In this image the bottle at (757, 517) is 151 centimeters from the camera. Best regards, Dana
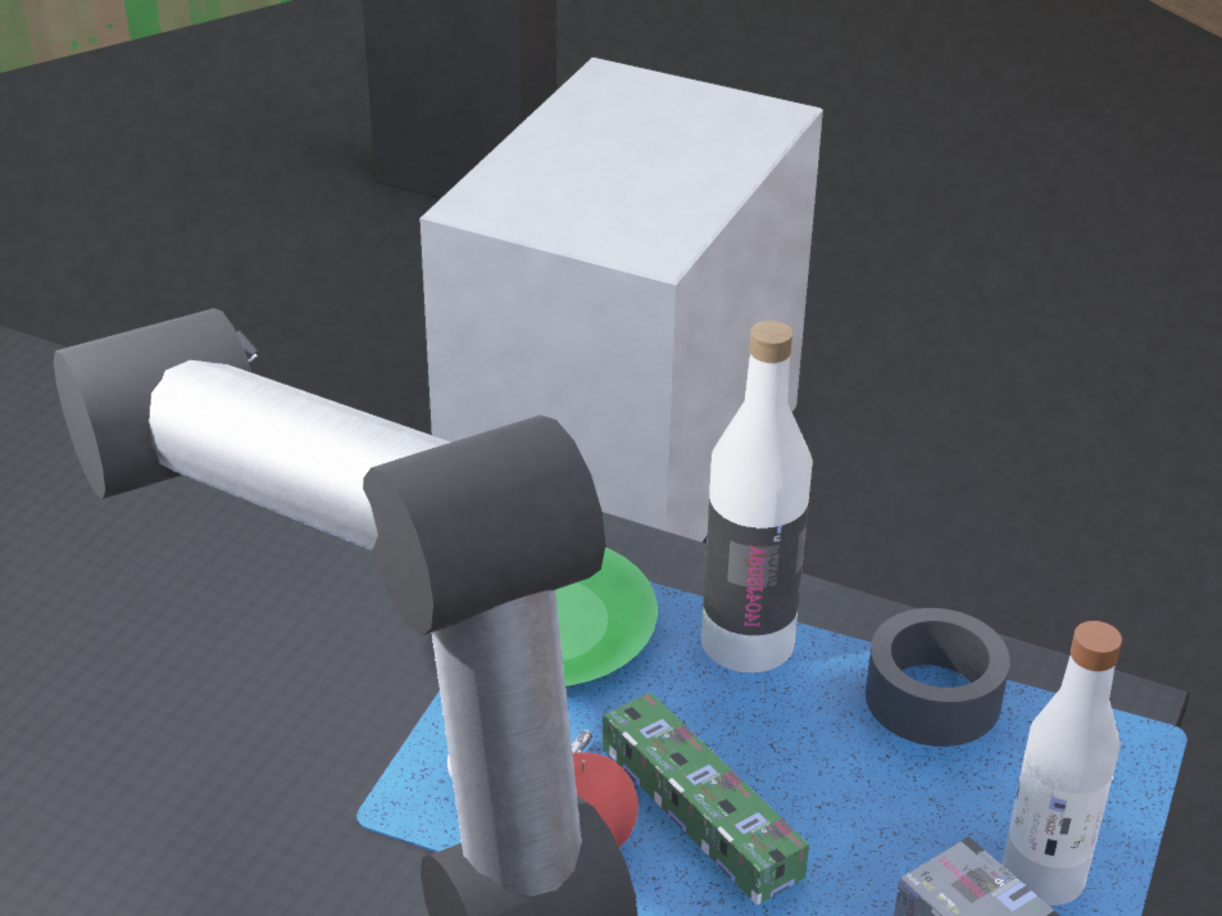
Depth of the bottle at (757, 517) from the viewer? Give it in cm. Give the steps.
Depth ≈ 151.0 cm (given)
There's nothing to calculate: the depth is 151.0 cm.
